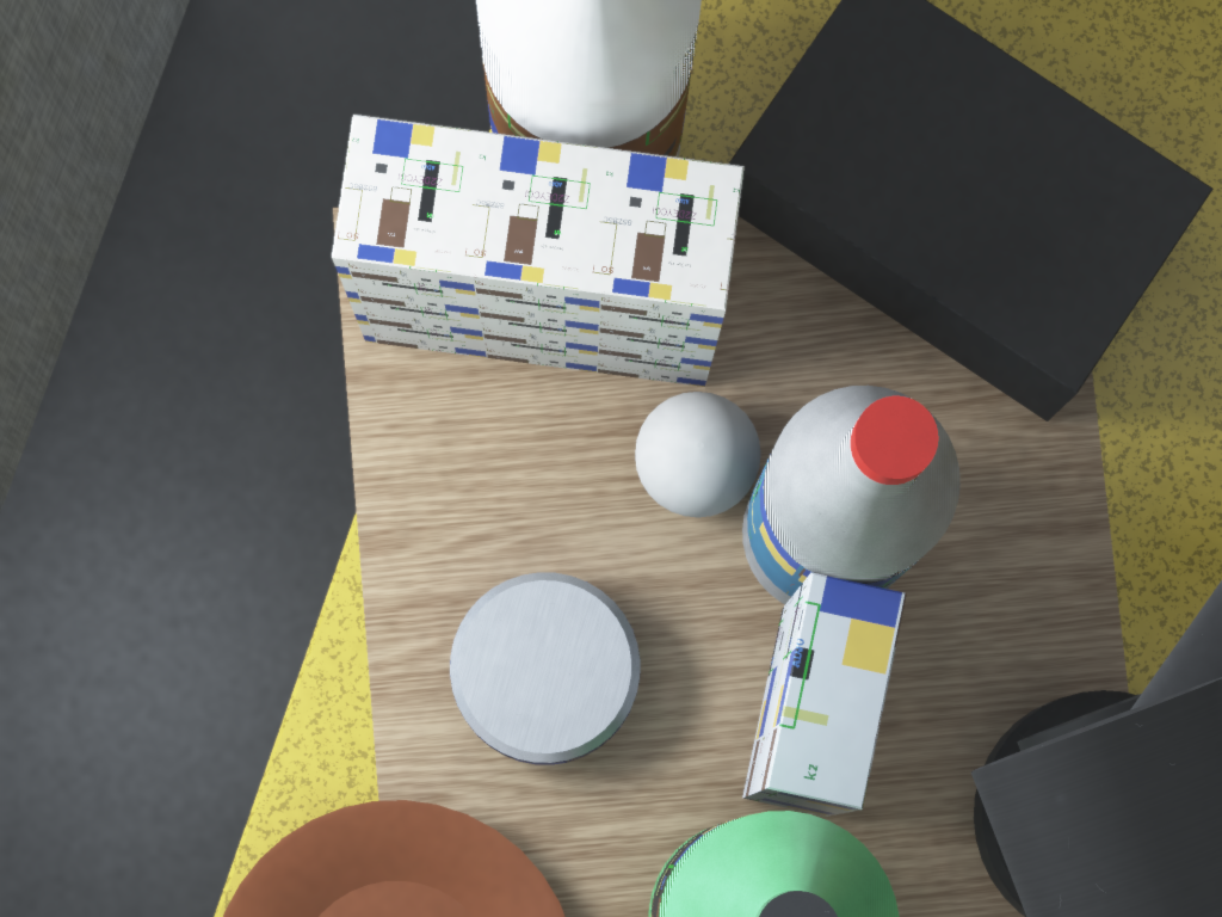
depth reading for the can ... 129cm
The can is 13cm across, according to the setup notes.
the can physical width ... 13cm
